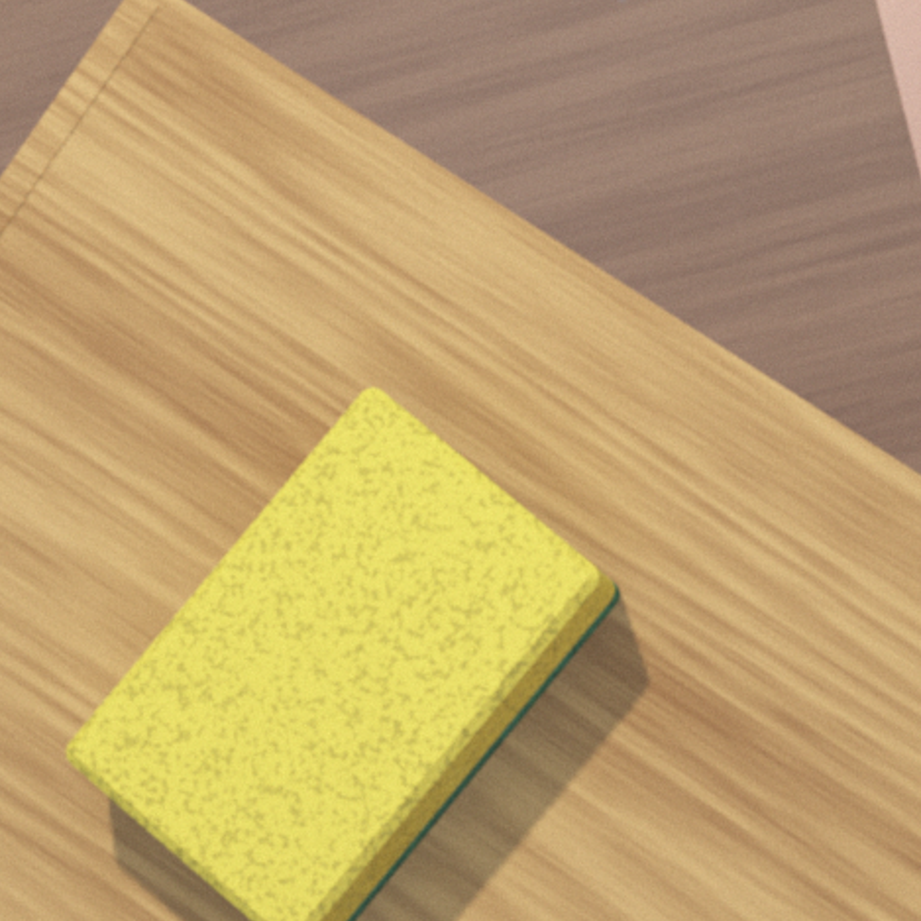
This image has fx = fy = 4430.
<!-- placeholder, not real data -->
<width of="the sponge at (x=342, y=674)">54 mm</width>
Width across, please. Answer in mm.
64
